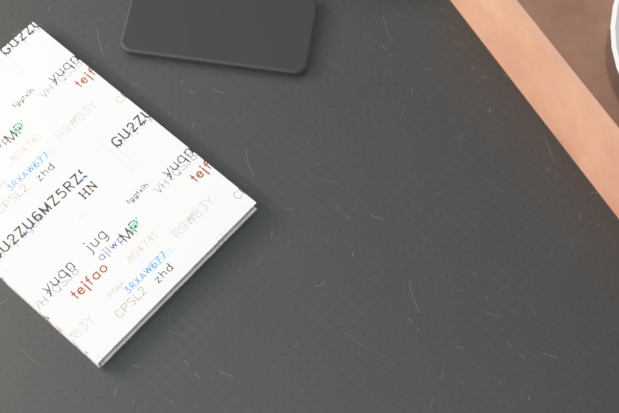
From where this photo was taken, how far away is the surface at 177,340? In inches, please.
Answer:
Approx. 34 inches.
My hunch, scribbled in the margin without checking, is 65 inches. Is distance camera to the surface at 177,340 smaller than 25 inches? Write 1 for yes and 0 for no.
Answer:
0
